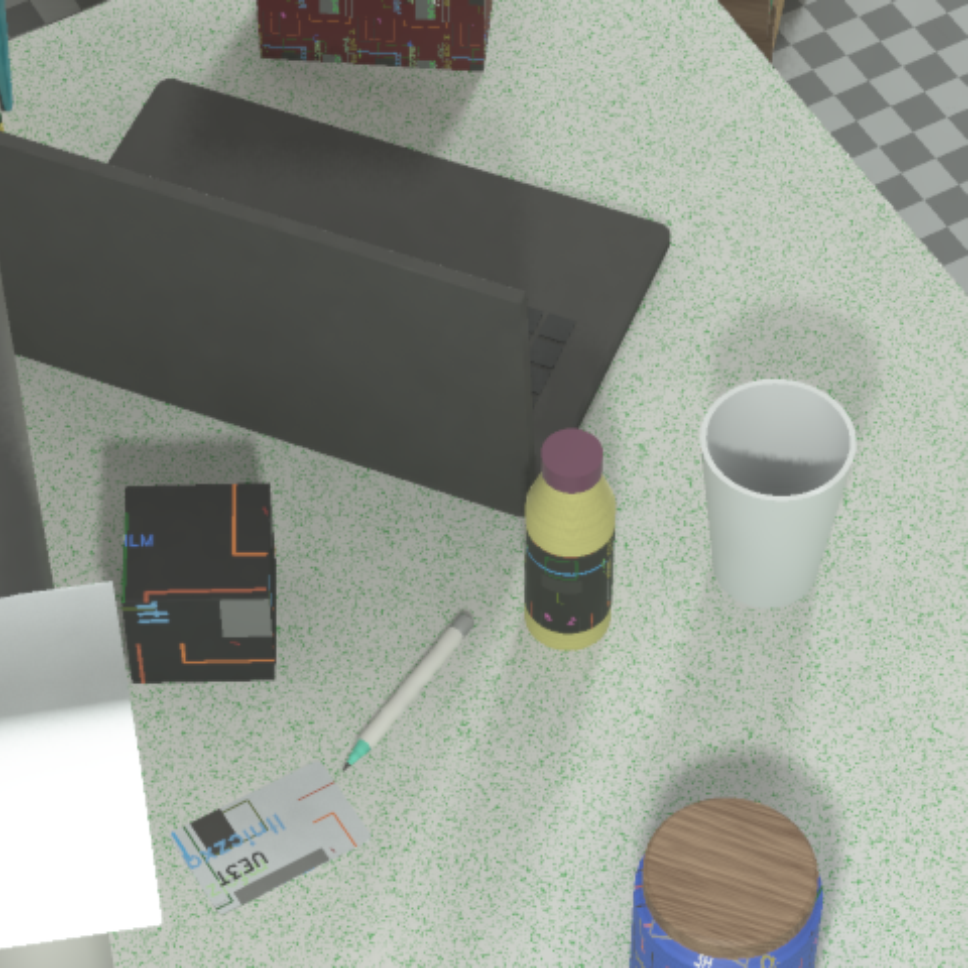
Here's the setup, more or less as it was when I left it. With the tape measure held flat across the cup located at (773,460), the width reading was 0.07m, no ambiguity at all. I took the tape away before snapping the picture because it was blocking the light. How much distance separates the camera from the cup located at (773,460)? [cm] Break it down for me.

Real size = 7.0 cm (given)
Endpoints: (704, 471), (835, 512)
Apparent size = √((835 − 704)² + (512 − 471)²) = 137 px
Focal length ≈ 3690 px
Distance from the camera = focal length × real size ÷ apparent size = 3690 × 7.0 ÷ 137 = 188.5 cm
